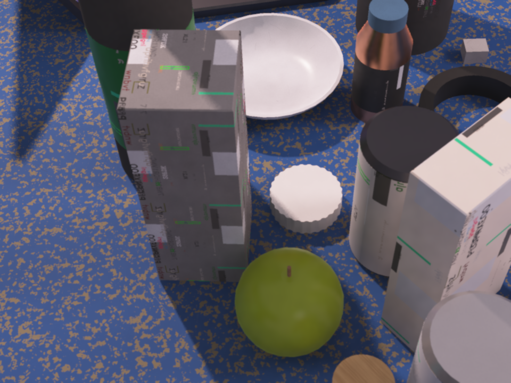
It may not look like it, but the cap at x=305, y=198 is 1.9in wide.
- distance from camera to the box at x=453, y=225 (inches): 14.4
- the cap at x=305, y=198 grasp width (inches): 1.9
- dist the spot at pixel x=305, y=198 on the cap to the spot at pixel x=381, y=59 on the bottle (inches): 4.2
